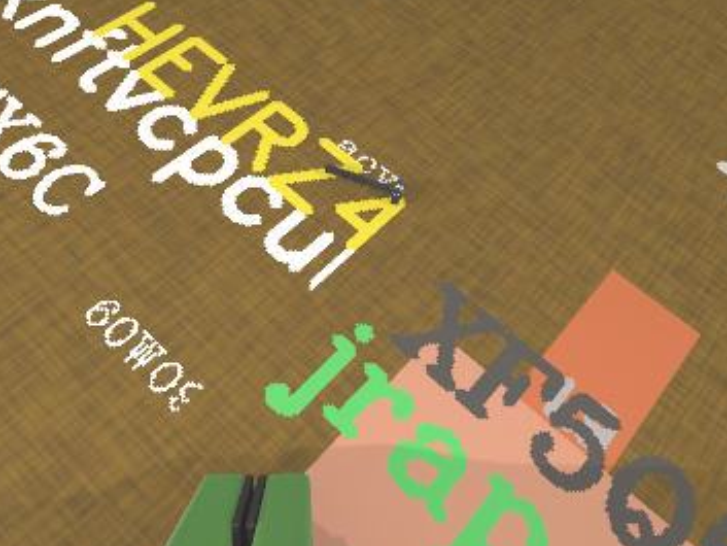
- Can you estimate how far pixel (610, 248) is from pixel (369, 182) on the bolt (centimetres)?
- 7.2 centimetres
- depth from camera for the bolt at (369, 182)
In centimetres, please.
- 17.7 centimetres
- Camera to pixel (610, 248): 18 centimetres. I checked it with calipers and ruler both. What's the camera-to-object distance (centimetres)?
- 18 centimetres
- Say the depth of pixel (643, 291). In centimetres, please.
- 17.4 centimetres
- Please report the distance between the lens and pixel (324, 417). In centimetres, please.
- 14.7 centimetres
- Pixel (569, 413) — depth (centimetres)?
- 15.5 centimetres
